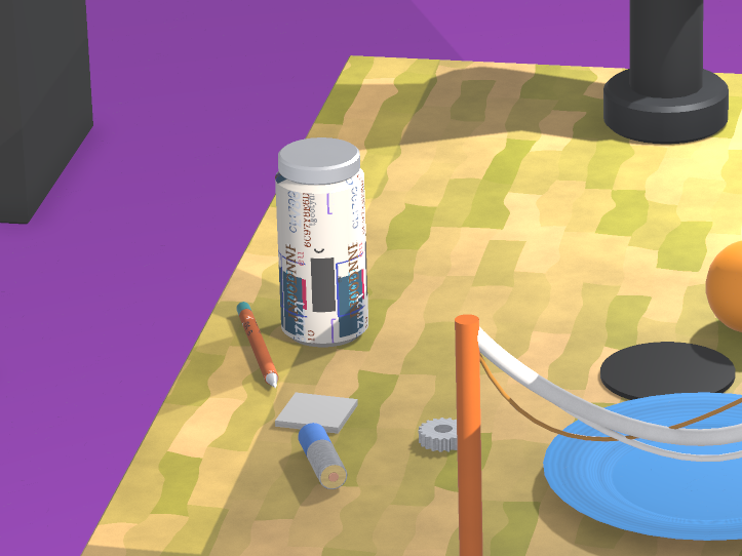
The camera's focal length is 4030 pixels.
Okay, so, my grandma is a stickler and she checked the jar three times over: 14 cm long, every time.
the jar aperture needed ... 6 cm
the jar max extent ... 14 cm
